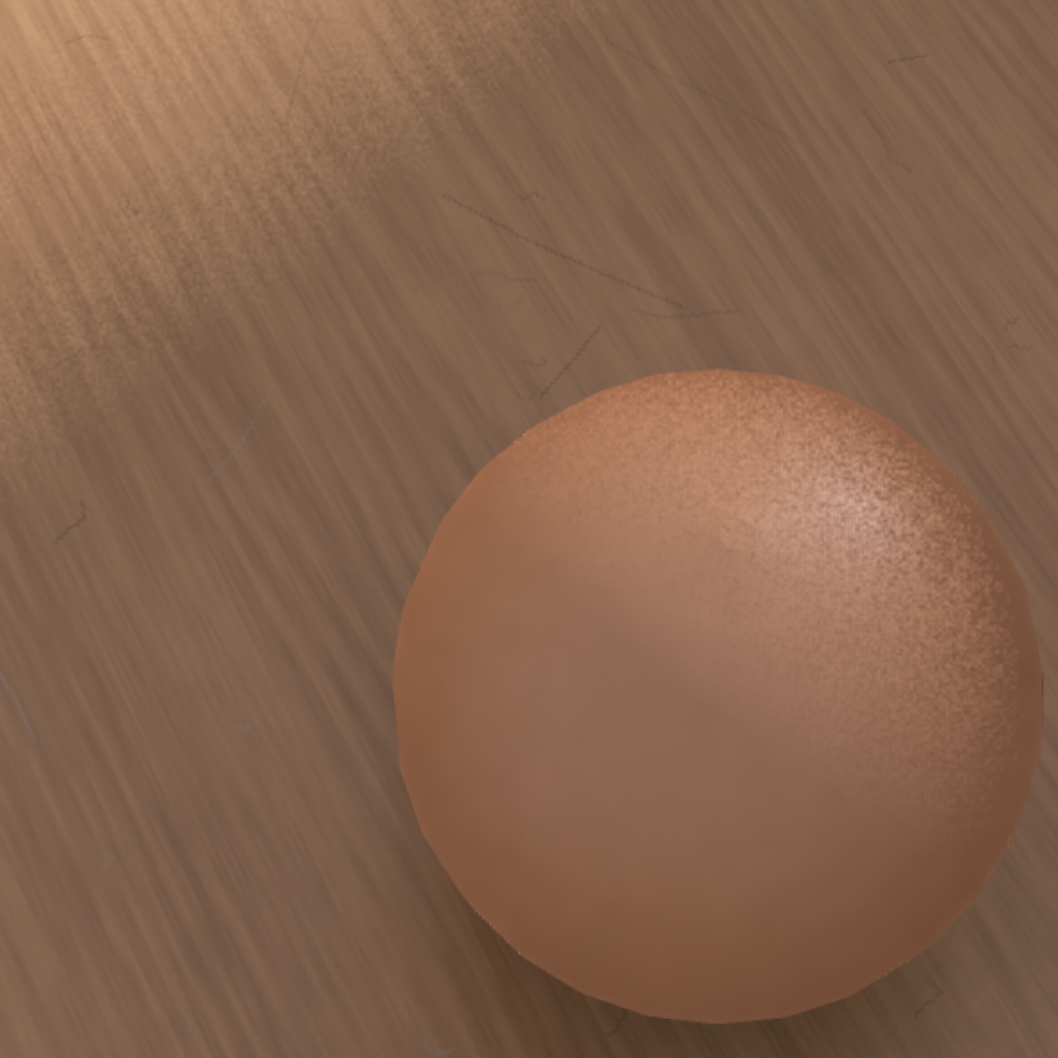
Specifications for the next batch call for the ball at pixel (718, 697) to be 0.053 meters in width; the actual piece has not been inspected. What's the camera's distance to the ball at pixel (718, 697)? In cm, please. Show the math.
Real size ≈ 5.4 cm
Edges: (486, 465), (947, 925)
Size in pixels = √((947 − 486)² + (925 − 465)²) = 651 px
Focal length ≈ 2860 px
Depth = focal length × real size ÷ size in pixels = 2860 × 5.4 ÷ 651 = 23.7 cm
